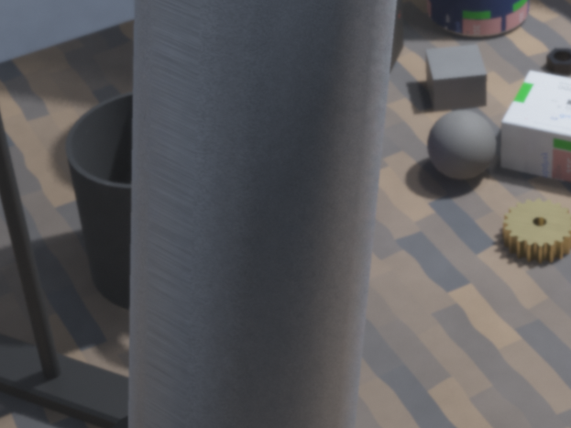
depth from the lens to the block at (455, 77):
96.5 cm
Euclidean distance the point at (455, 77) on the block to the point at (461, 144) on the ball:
8.4 cm
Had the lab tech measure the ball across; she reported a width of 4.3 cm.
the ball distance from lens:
92.9 cm
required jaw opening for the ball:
4.3 cm
